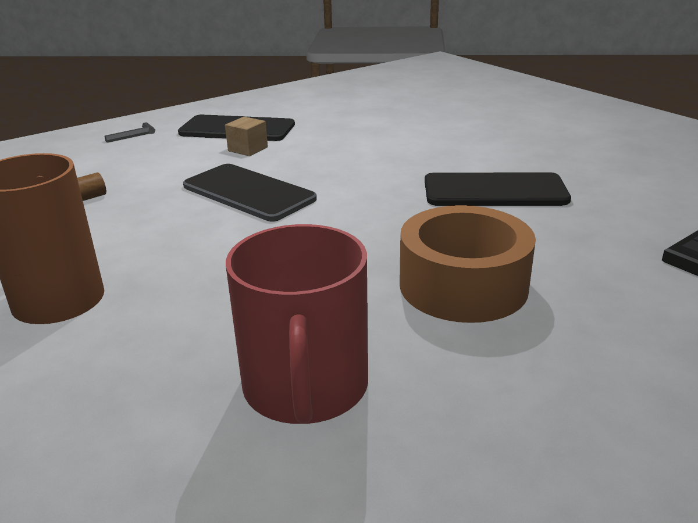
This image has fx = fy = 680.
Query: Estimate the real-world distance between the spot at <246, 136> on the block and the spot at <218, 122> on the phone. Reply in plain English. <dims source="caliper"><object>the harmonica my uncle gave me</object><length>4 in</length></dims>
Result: The direct distance between the spot at <246, 136> on the block and the spot at <218, 122> on the phone works out to 4.7 in.
